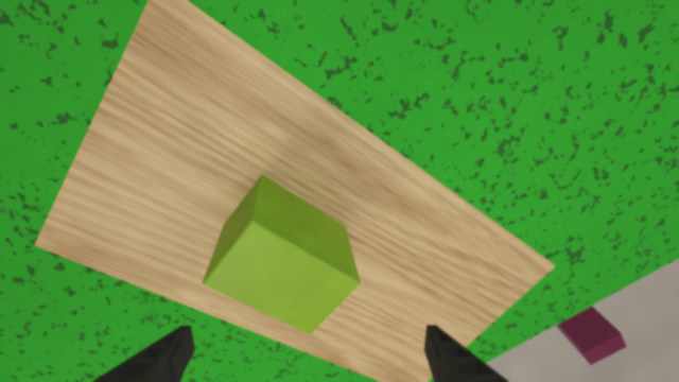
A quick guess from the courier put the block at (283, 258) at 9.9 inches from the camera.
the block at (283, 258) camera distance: 7.9 inches
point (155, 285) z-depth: 11 inches
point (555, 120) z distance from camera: 10.2 inches
